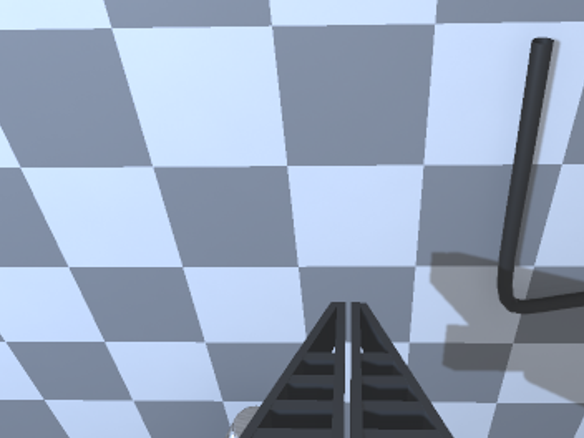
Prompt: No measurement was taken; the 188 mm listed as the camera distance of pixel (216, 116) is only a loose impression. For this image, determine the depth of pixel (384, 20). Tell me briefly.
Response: 120 mm or so.

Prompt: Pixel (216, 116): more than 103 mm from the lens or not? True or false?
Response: True

